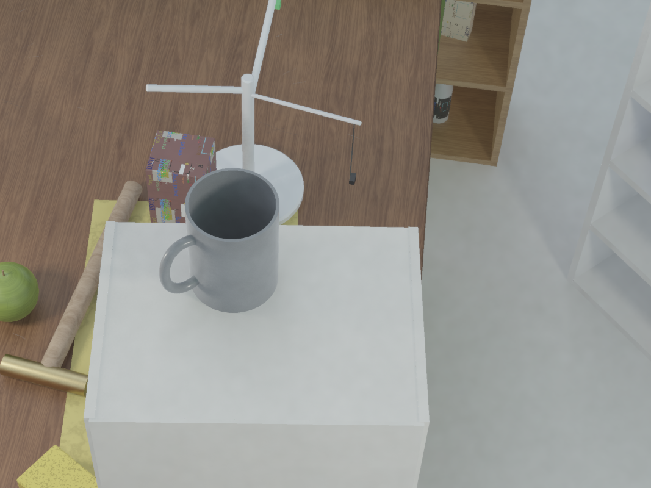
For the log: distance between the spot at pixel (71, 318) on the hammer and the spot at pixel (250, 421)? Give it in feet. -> The straight-line distance between the spot at pixel (71, 318) on the hammer and the spot at pixel (250, 421) is 1.9 ft.
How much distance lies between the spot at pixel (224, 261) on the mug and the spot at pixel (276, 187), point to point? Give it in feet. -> The straight-line distance between the spot at pixel (224, 261) on the mug and the spot at pixel (276, 187) is 2.2 ft.
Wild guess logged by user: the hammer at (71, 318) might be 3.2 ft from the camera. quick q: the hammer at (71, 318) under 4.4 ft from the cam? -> no
